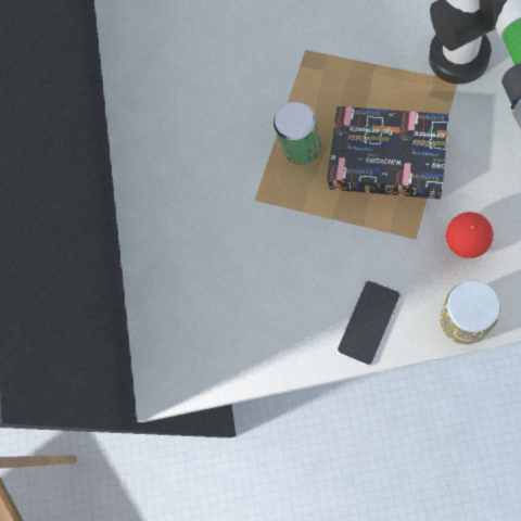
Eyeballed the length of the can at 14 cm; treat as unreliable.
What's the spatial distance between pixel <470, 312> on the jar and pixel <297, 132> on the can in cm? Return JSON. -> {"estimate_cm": 42.1}
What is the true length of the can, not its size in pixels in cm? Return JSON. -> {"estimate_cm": 11.8}
